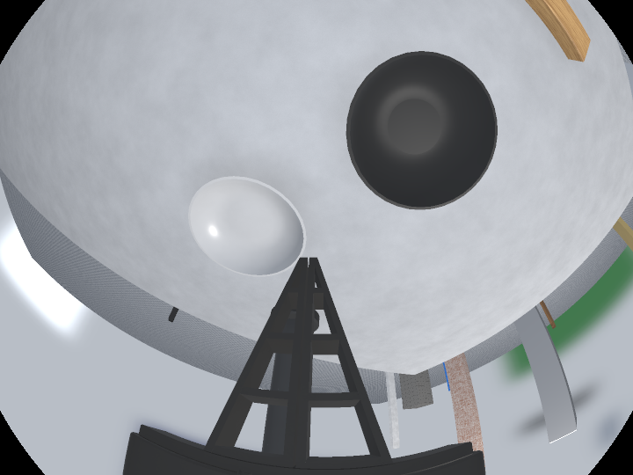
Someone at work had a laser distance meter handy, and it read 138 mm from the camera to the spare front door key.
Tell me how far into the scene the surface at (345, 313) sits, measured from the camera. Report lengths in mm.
The surface at (345, 313) has a depth from the camera of 381 mm.
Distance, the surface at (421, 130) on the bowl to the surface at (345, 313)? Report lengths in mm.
The surface at (421, 130) on the bowl and the surface at (345, 313) are 314 mm apart.
